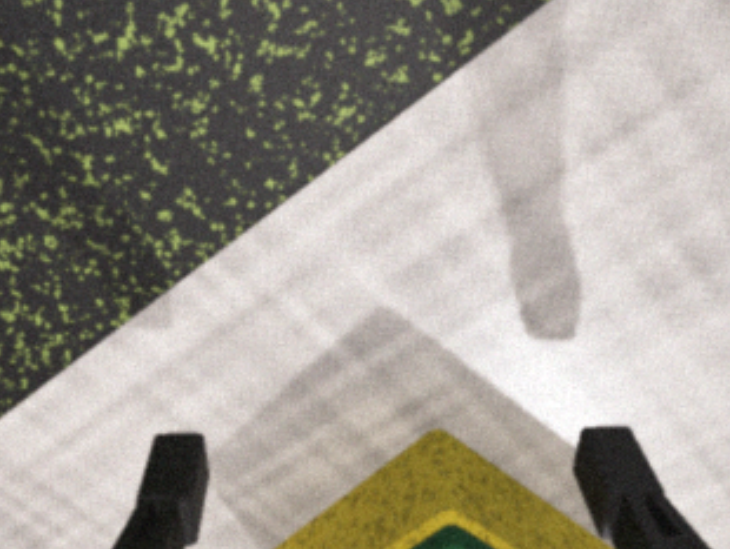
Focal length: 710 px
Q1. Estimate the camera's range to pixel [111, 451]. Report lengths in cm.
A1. 15 centimeters

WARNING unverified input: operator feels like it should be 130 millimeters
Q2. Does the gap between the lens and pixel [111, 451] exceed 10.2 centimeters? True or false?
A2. true

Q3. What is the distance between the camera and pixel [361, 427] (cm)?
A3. 14.7 centimeters

